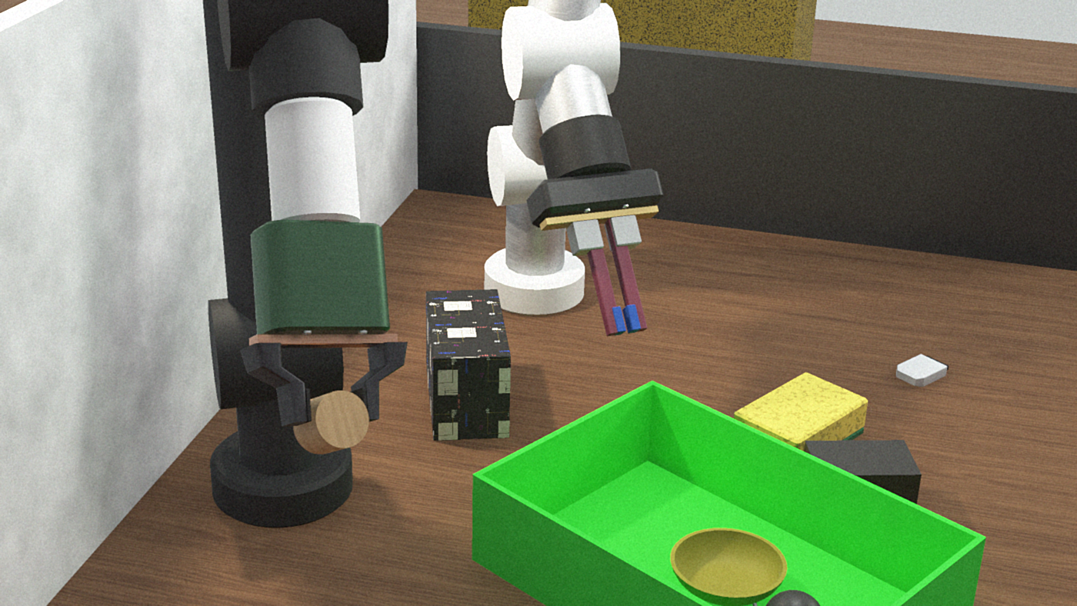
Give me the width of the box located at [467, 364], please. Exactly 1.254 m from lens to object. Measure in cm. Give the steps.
Distance from the camera = 125.4 cm, as given
Opposite edges: (426, 365), (510, 363)
Apparent size = √((510 - 426)² + (365 - 363)²) = 84 px
Focal length ≈ 1550 px
Physical size = distance from the camera × apparent size / focal length = 125.4 × 84 / 1550 = 6.8 cm
